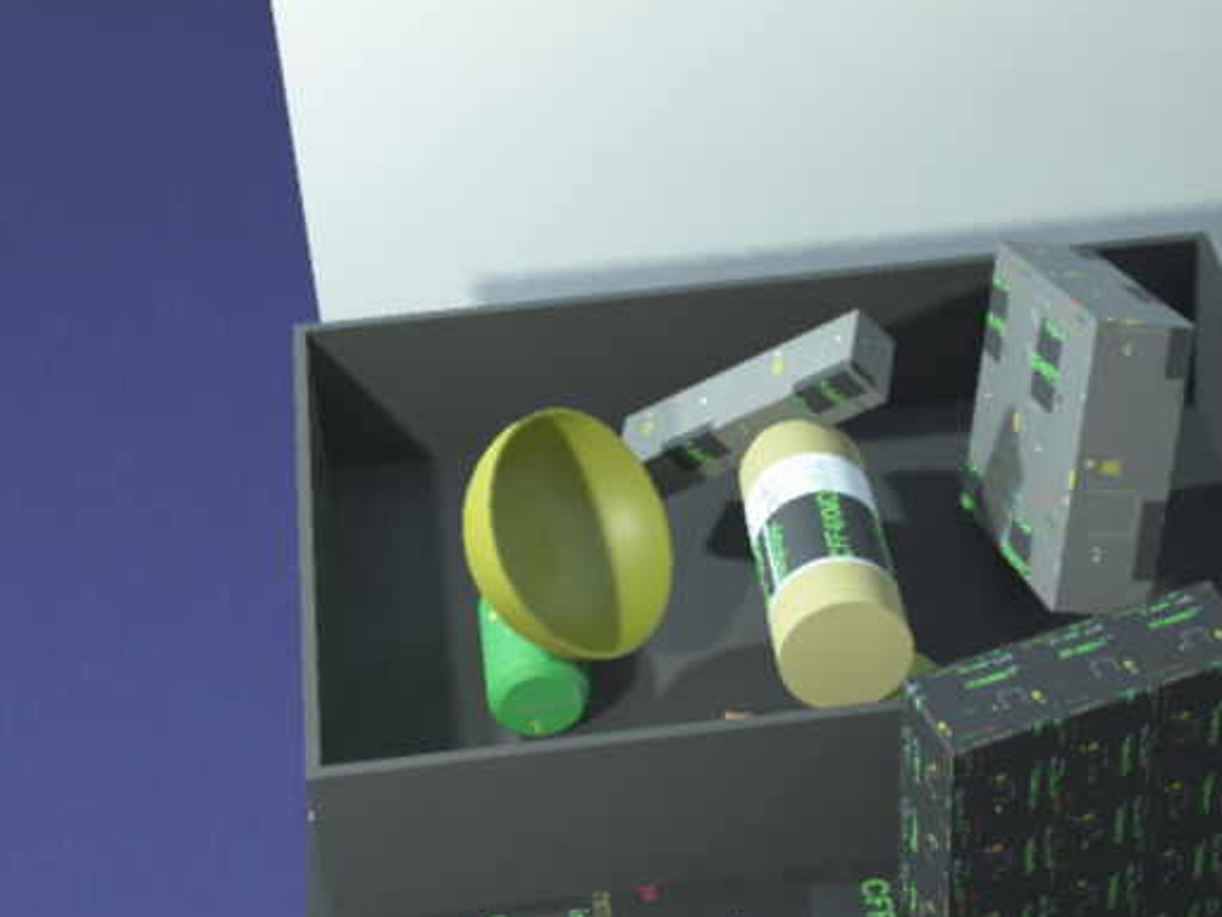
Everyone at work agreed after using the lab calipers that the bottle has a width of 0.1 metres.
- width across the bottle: 0.1 metres
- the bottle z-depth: 2.09 metres
